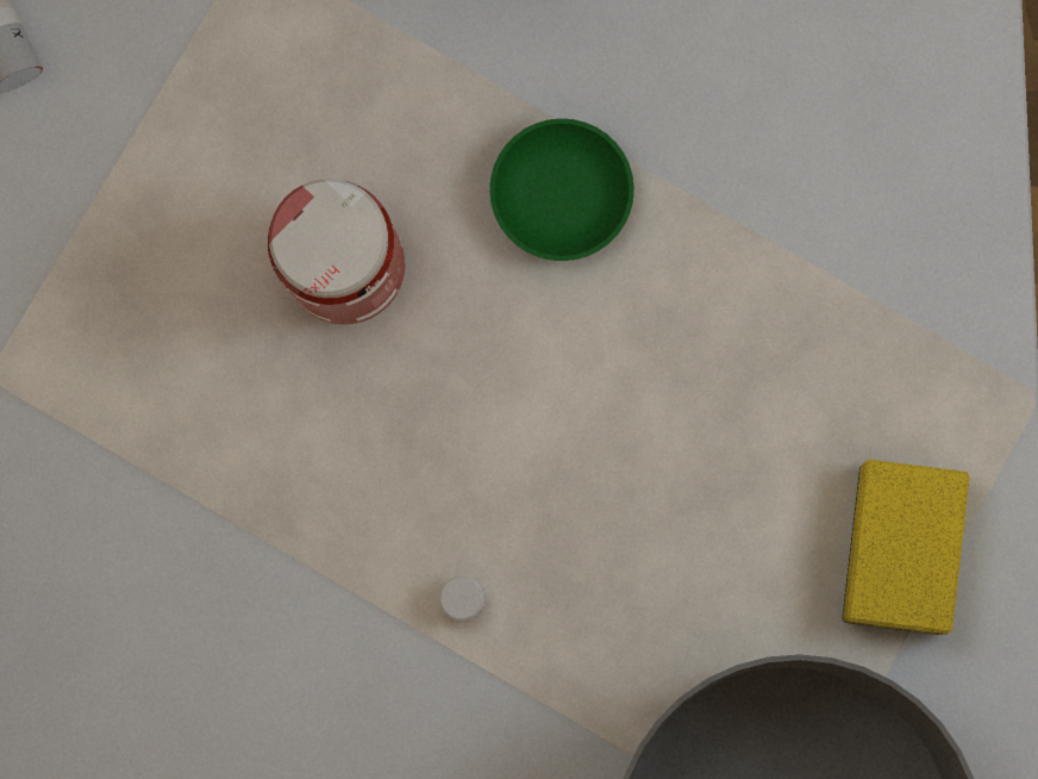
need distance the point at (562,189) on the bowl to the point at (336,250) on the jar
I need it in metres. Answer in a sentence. The direct distance between the point at (562,189) on the bowl and the point at (336,250) on the jar works out to 0.17 m.
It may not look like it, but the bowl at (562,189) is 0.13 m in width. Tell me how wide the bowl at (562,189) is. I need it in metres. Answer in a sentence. For the bowl at (562,189), the width is 0.13 m.
